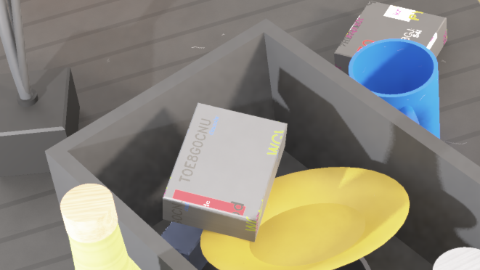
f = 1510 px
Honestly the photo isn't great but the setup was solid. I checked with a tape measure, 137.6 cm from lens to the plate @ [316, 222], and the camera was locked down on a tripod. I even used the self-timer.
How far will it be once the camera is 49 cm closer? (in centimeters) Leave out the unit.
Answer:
88.6
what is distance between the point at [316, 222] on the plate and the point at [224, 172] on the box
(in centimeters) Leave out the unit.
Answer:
9.5
